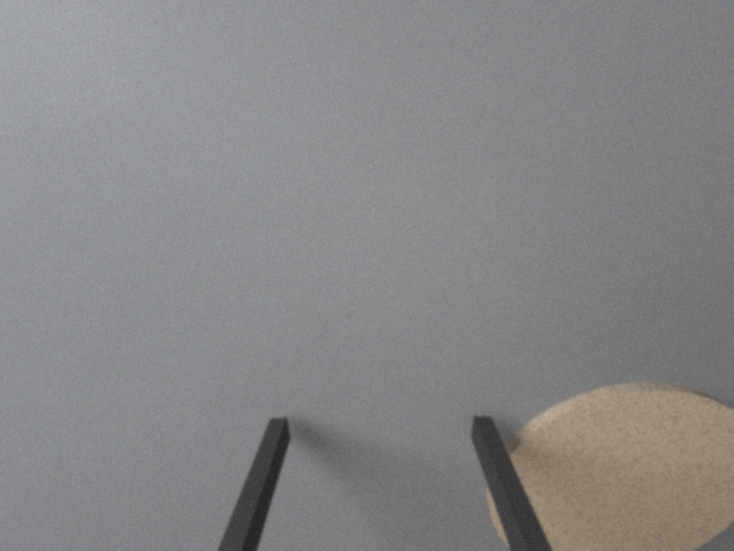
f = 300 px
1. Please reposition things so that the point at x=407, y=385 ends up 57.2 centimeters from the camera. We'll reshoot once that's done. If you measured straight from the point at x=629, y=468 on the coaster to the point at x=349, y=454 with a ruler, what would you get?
The distance from the point at x=629, y=468 on the coaster to the point at x=349, y=454 is 9.9 centimeters.
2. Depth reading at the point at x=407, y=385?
The scene depth at the point at x=407, y=385 is 9.9 centimeters.
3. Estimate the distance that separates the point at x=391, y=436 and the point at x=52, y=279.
From the point at x=391, y=436 to the point at x=52, y=279 it is 11.9 centimeters.
